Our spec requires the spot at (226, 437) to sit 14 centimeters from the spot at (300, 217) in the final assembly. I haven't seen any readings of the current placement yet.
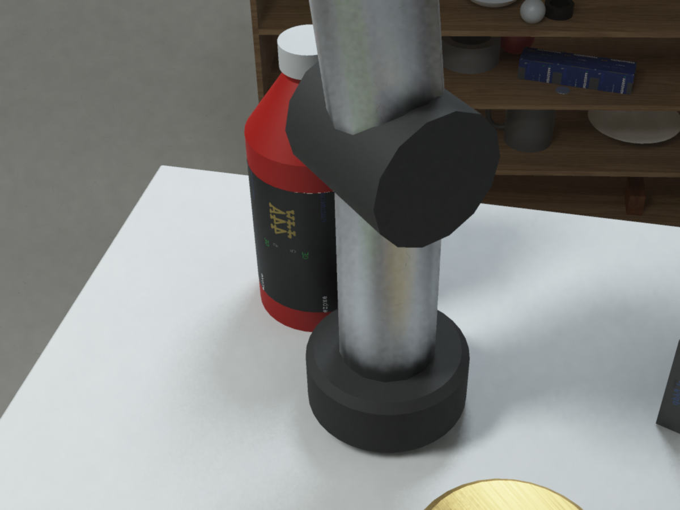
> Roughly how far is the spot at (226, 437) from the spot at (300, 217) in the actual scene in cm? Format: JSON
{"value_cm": 11.3}
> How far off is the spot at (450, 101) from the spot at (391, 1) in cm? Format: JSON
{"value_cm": 5.5}
